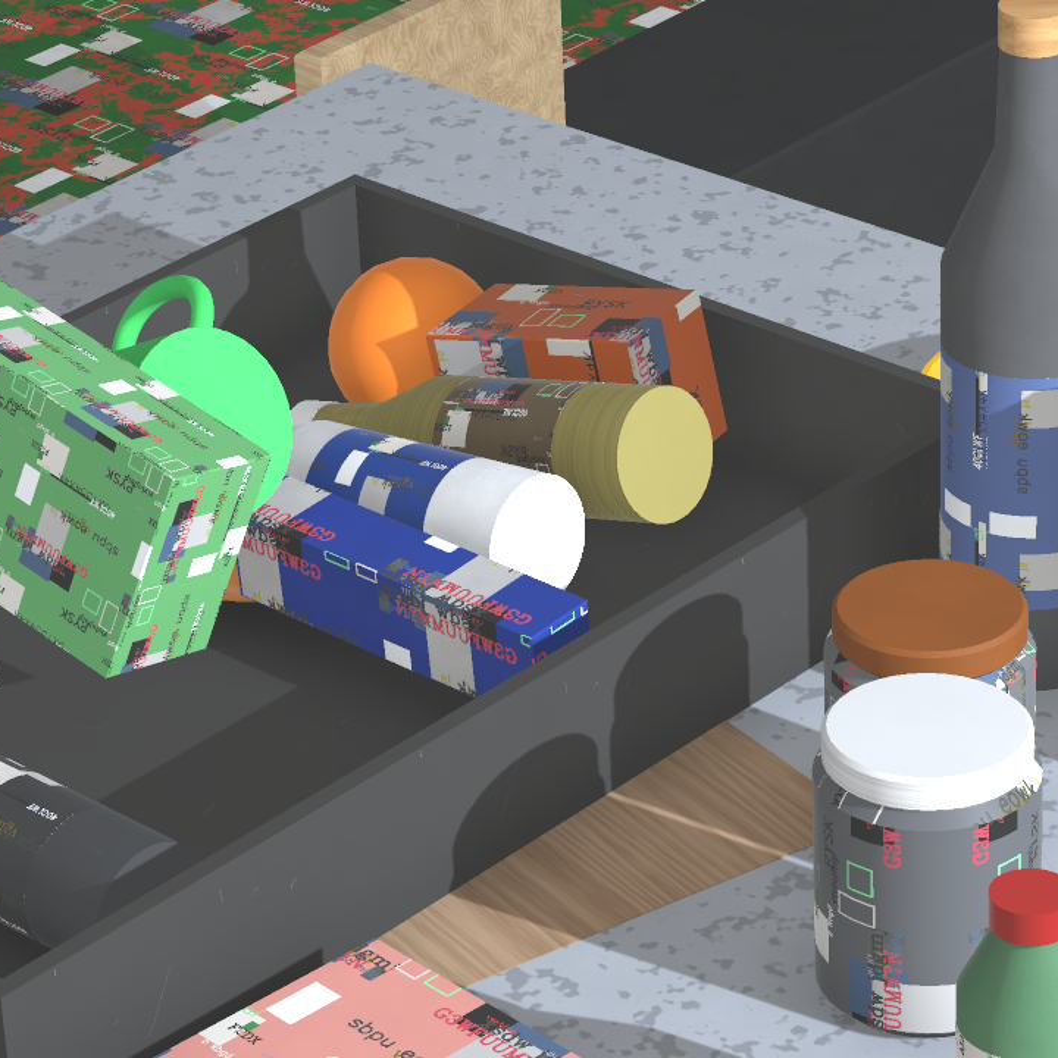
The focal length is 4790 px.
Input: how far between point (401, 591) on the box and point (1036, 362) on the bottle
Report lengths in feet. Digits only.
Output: 0.9
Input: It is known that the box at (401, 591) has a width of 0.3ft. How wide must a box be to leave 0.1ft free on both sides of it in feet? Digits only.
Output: 0.5
